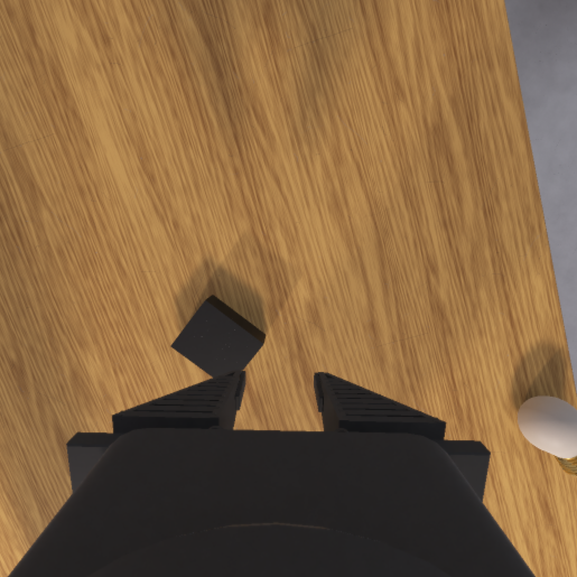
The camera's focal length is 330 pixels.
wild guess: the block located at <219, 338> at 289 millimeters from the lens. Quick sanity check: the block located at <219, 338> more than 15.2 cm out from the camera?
yes
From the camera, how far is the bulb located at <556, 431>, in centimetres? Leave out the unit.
21
